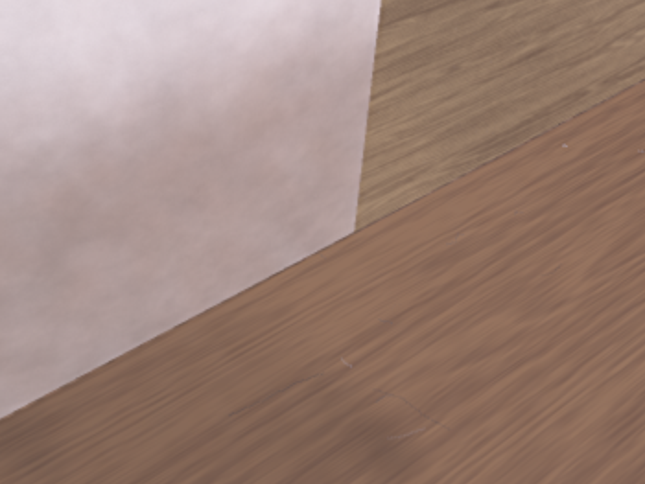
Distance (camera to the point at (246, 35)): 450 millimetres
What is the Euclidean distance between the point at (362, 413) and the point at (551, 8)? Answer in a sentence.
Going straight from the point at (362, 413) to the point at (551, 8) covers 1267 millimetres.
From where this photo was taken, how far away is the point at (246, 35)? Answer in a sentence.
The depth of the point at (246, 35) is 450 millimetres.
